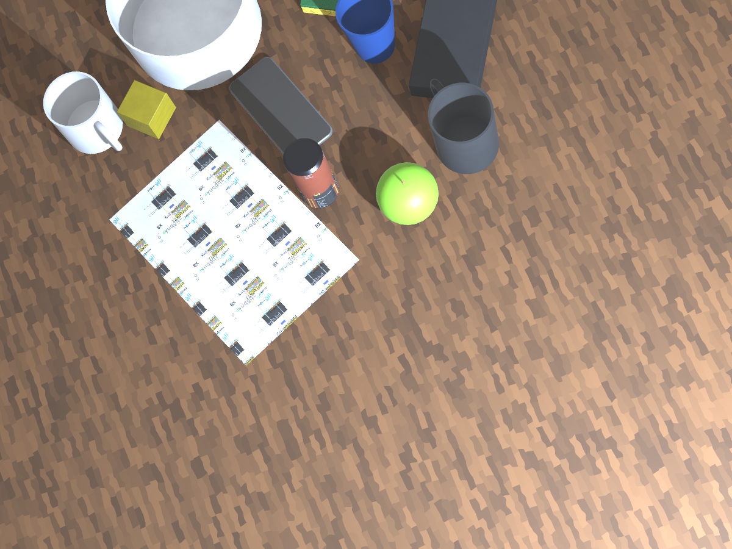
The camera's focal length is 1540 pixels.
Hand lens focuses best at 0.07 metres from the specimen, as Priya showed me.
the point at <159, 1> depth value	2.25 metres
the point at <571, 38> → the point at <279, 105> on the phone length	0.42 metres
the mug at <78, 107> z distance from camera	2.22 metres
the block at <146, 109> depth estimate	2.15 metres
